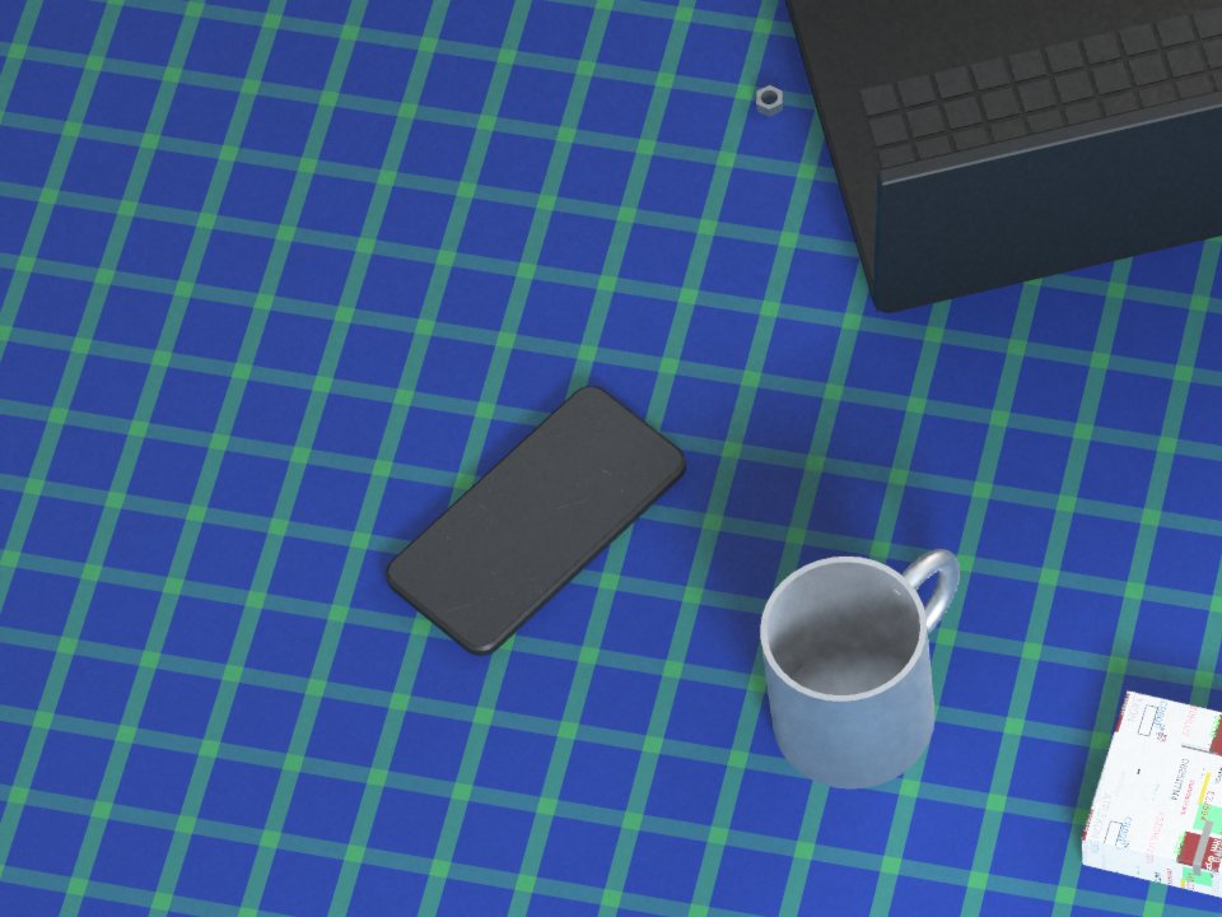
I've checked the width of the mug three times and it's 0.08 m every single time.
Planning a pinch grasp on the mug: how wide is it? 0.08 m
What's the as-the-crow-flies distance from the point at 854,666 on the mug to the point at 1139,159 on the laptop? 0.29 m
